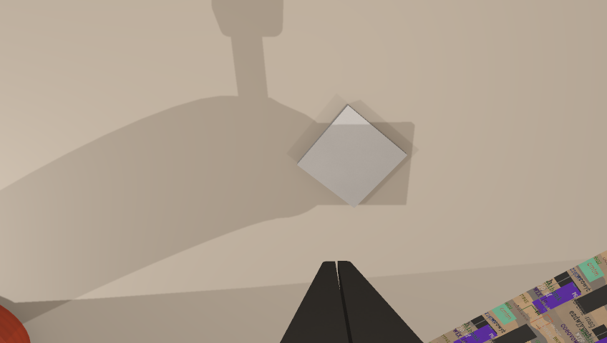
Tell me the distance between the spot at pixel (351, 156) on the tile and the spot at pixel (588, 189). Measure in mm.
153 mm
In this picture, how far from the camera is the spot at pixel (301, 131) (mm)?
206 mm
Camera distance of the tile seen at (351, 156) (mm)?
206 mm
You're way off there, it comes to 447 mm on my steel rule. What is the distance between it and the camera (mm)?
447 mm
